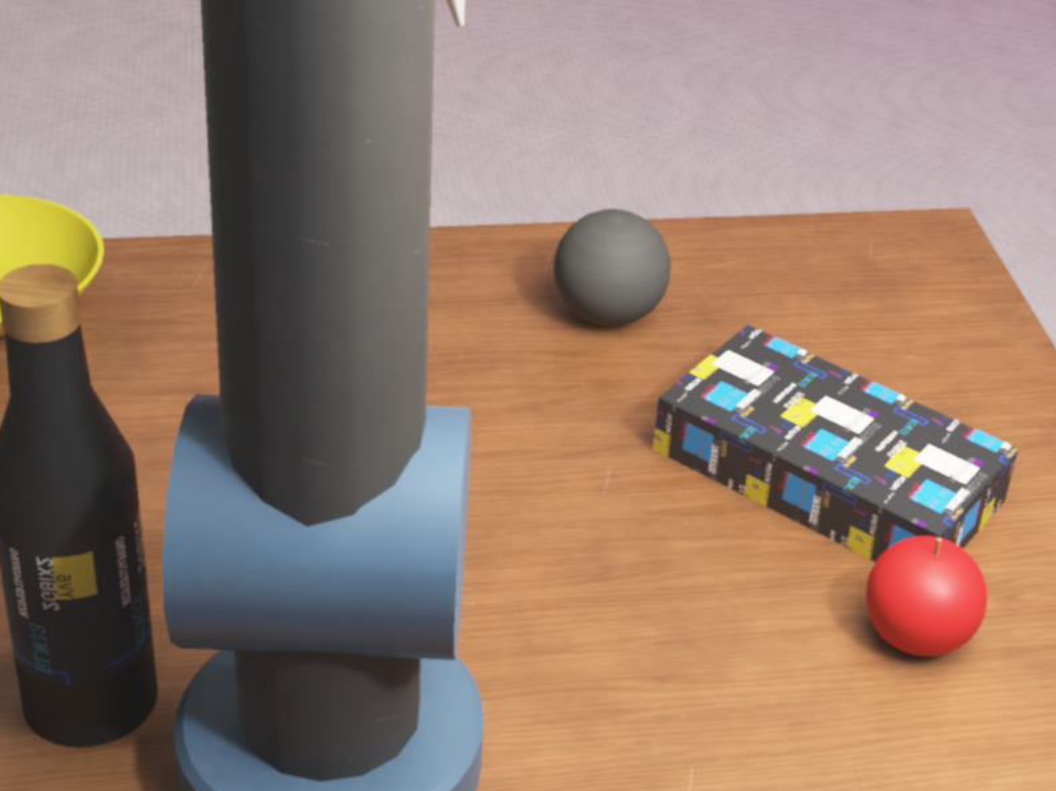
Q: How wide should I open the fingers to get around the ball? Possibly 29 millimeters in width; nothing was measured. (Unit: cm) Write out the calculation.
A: Distance from the camera: about 110.7 cm
Edges: (553, 267), (670, 267)
Span in the image = 670 - 553 = 117 px
Focal length: about 1870 px
True span = distance from the camera * span in the image / focal length = 110.7 * 117 / 1870 = 6.9 cm
